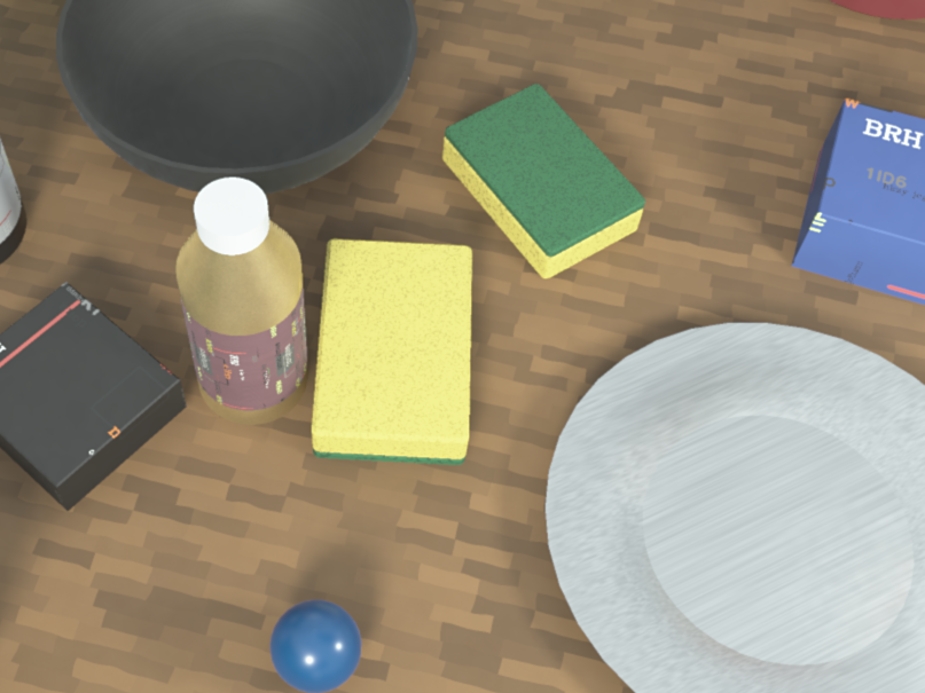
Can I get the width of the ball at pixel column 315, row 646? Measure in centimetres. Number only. 3.8
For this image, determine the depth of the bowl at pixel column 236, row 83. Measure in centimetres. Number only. 75.6
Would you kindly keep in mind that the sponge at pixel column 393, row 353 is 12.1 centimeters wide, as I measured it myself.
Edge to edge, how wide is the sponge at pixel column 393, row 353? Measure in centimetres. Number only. 12.1
